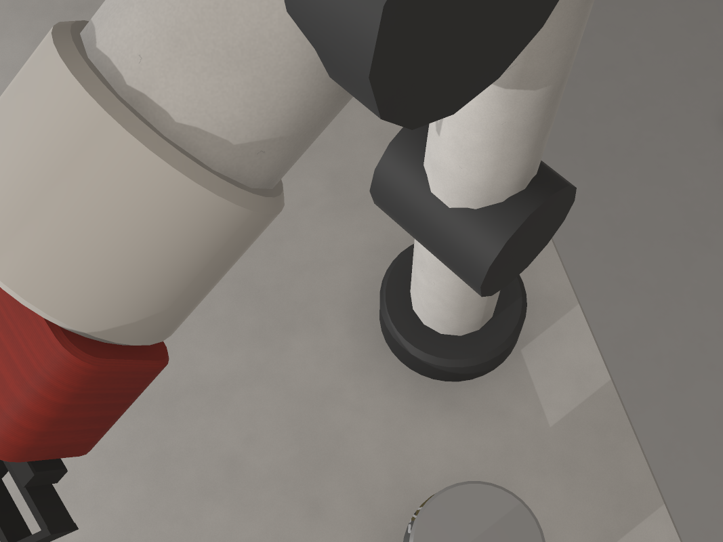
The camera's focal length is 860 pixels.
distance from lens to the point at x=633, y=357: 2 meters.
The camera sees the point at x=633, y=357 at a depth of 2 meters.
